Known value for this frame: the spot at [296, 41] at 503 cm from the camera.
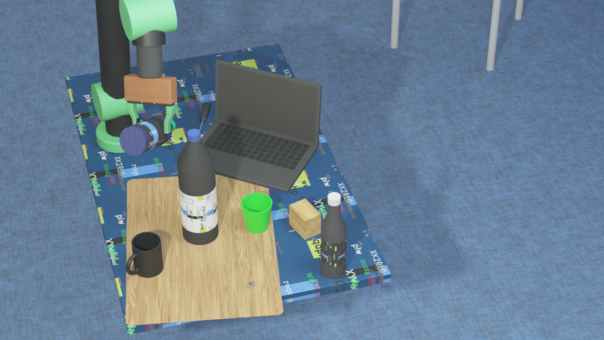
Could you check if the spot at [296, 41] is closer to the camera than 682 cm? yes
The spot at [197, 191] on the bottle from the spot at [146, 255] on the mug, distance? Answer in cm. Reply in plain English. Straight line: 19 cm.
